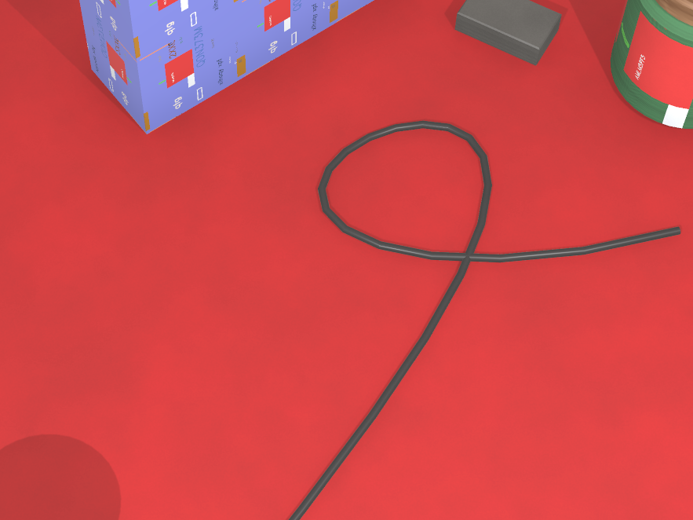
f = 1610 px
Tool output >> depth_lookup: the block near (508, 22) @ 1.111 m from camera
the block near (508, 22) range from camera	1.111 m.
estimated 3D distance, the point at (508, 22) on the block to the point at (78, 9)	0.301 m.
